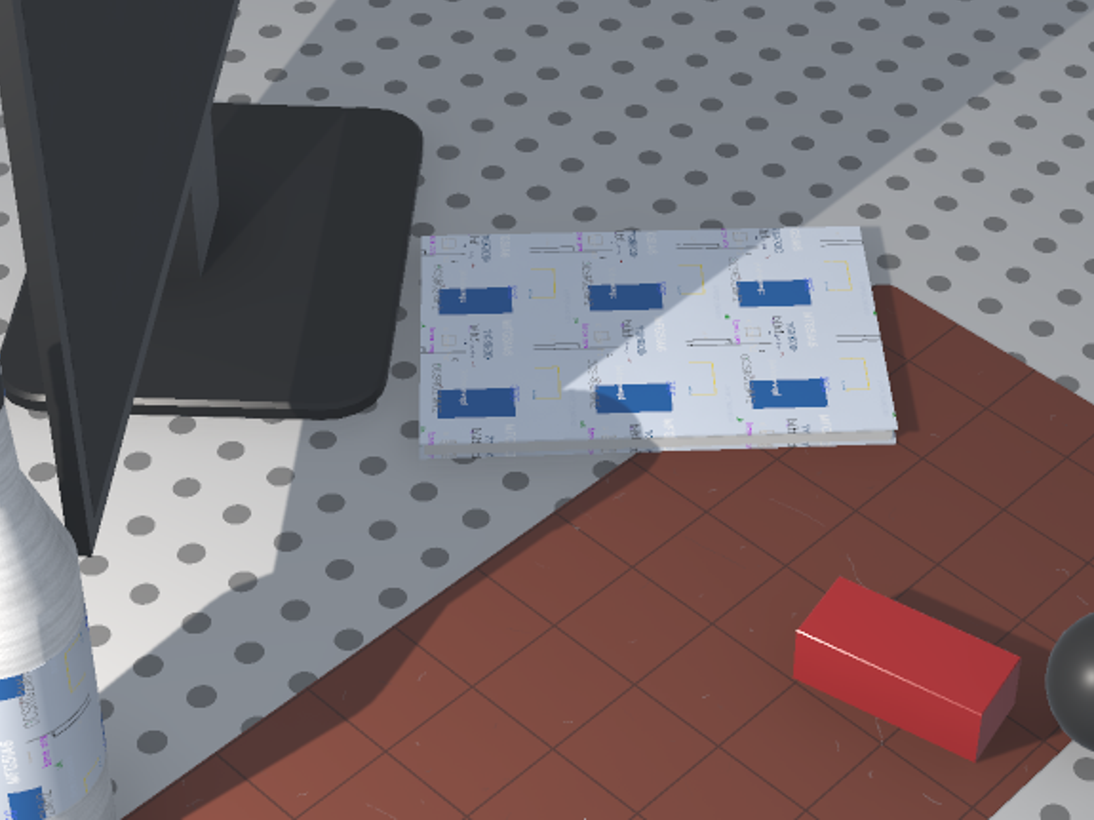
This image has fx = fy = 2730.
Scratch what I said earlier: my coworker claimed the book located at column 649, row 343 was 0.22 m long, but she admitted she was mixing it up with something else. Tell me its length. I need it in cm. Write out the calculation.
Depth ~ 122.9 cm
Endpoints: (422, 347), (878, 333)
Apparent span = sqrt((878 - 422)**2 + (347 - 333)**2) = 456 px
Physical span = depth * apparent span / focal length = 122.9 * 456 / 2730 = 20.5 cm
